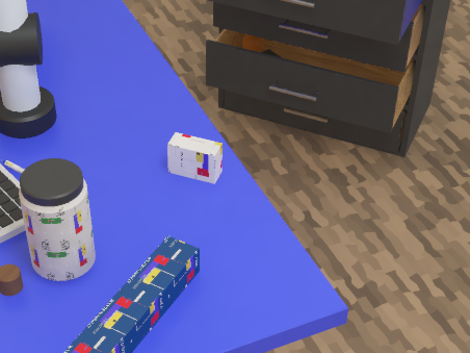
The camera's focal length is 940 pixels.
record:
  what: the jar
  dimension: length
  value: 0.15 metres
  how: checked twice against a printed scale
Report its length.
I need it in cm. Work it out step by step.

True size ≈ 15.0 cm (your figure)
No estimate is needed, so the answer is 15.0 cm.
